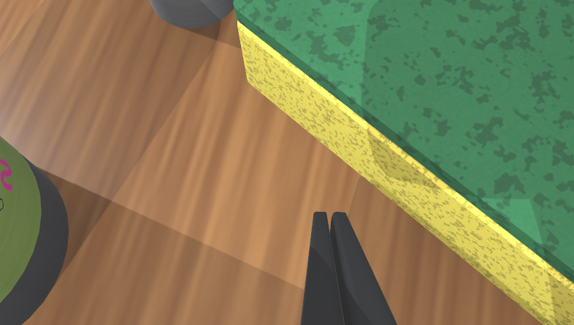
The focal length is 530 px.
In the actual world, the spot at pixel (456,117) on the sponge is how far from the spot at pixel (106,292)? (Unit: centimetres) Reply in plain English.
approx 8.7 cm

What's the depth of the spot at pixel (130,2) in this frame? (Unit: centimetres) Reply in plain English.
Its depth is about 15.7 cm.

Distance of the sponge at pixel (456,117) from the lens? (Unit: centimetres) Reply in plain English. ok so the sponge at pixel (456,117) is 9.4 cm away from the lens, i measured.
It's 9.4 cm away.

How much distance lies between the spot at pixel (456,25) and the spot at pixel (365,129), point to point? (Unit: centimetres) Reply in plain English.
I get 2.6 cm.

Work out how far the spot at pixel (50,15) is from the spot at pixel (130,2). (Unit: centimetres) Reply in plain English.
Straight line: 2.2 cm.

